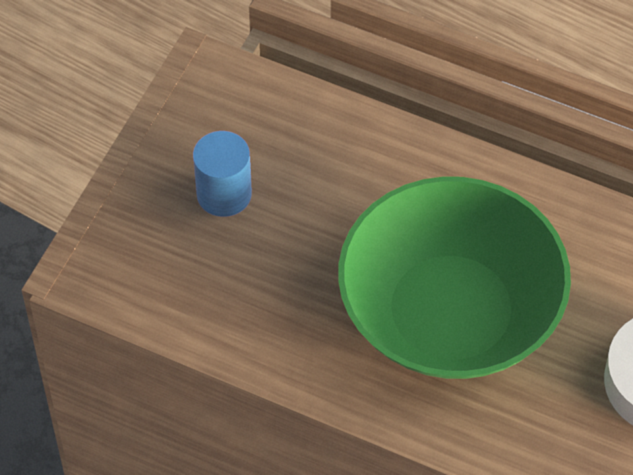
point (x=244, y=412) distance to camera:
44.2in
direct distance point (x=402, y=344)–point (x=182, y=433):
5.7in
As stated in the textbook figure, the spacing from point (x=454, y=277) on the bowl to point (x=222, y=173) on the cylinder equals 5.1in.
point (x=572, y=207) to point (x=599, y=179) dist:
2.6in
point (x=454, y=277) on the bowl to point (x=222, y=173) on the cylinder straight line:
5.1in
